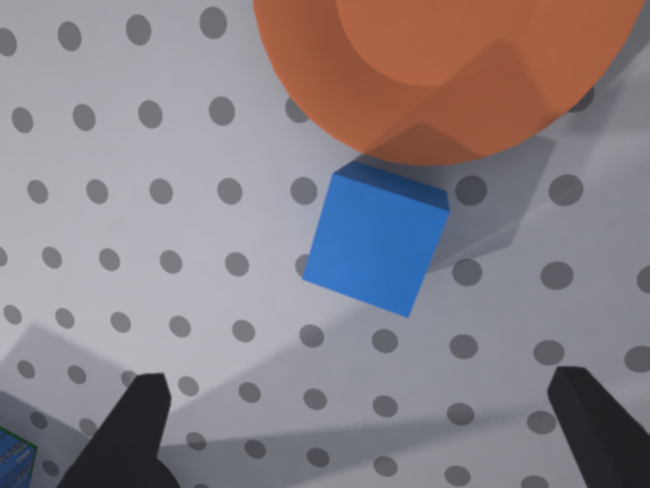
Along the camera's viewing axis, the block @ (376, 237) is 193 mm out.
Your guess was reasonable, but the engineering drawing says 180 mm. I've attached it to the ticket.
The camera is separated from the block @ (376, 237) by 180 mm.
